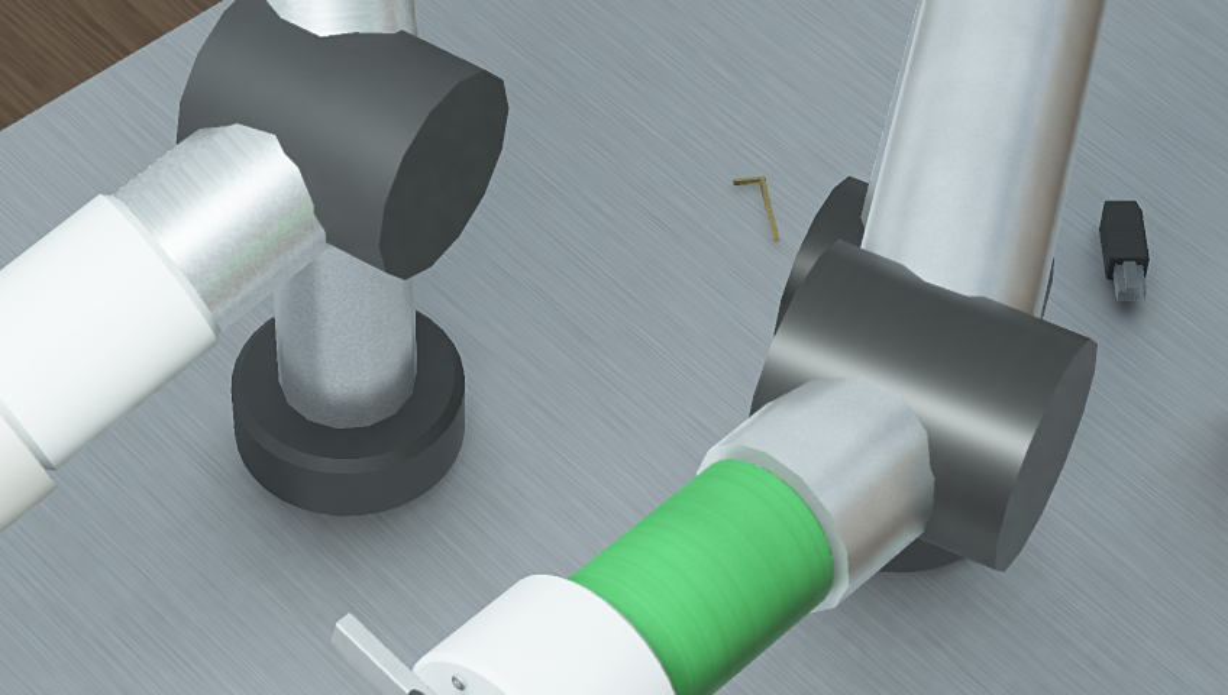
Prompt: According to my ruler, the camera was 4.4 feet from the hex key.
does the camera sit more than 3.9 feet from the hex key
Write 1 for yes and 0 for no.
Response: 1

